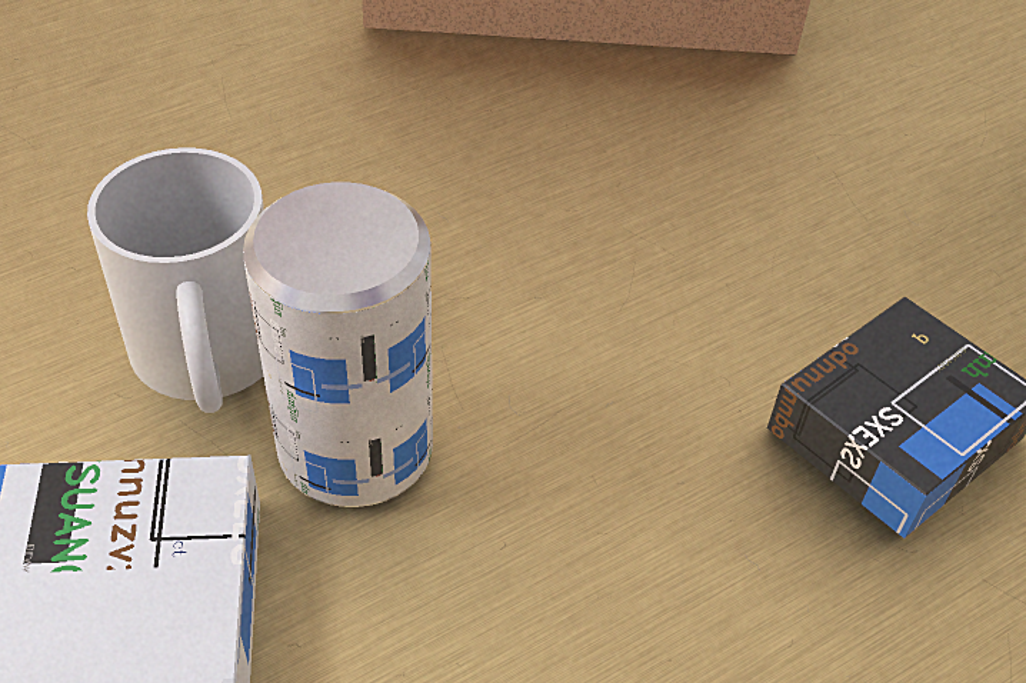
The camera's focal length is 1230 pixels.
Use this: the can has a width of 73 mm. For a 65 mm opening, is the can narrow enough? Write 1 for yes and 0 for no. 0
